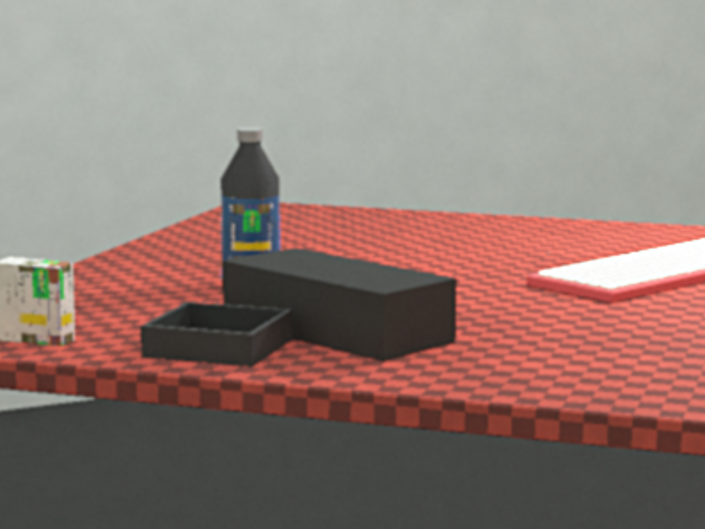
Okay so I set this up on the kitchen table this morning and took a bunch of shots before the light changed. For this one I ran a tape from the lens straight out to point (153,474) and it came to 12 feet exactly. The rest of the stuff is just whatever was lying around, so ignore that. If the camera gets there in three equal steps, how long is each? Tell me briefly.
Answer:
That would be 4 feet.
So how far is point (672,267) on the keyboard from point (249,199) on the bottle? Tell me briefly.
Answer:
I get 1.8 feet.
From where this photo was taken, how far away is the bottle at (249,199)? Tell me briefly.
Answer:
That's 6.2 feet.
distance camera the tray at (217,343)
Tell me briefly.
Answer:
5.2 feet from the camera.
